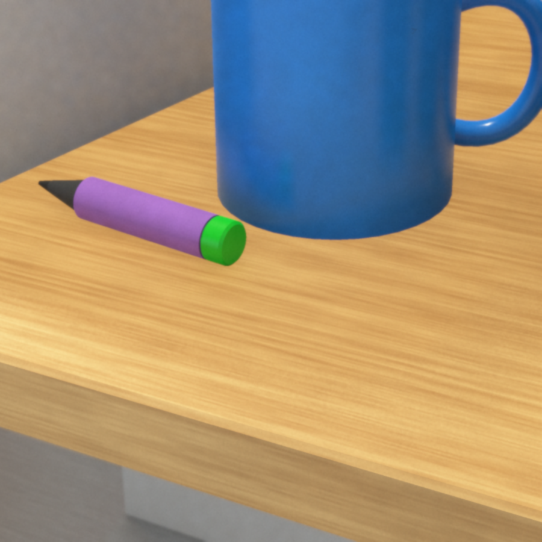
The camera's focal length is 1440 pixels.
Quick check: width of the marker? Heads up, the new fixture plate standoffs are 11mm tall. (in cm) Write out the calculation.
Depth ≈ 52.7 cm
Endpoints: (134, 236), (148, 193)
Size in pixels = √((148 - 134)² + (236 - 193)²) = 45 px
Actual size = depth × size in pixels / focal length = 52.7 × 45 / 1440 = 1.6 cm
